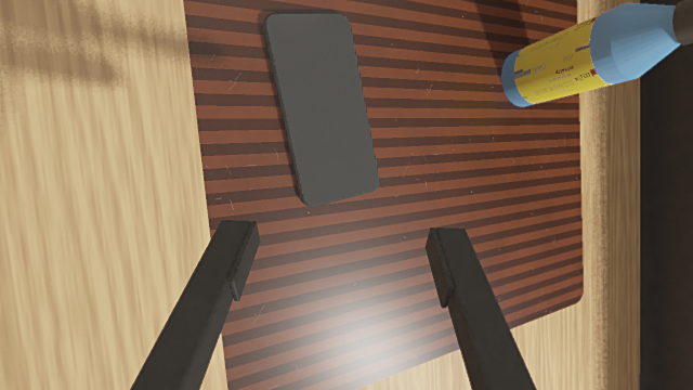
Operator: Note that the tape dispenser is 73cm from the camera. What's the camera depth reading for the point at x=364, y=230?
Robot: 26.2cm
